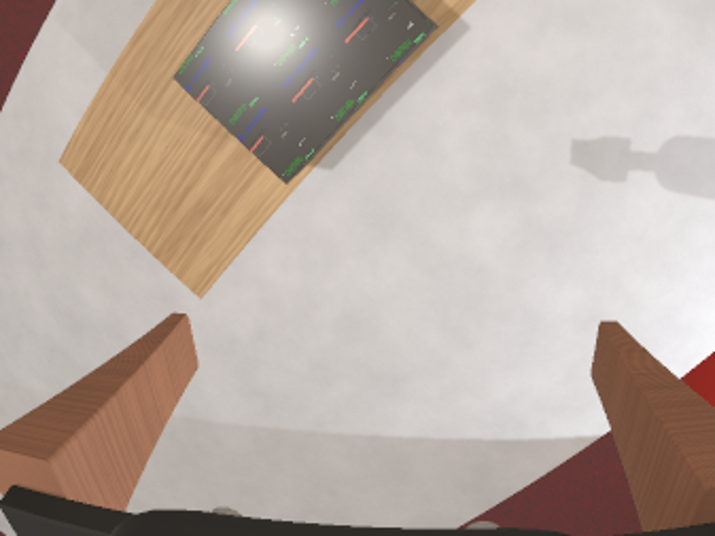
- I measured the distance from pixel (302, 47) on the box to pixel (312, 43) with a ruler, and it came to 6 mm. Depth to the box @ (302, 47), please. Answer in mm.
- around 269 mm
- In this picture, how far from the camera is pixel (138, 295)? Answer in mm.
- around 407 mm
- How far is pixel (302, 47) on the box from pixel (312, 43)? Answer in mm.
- 6 mm
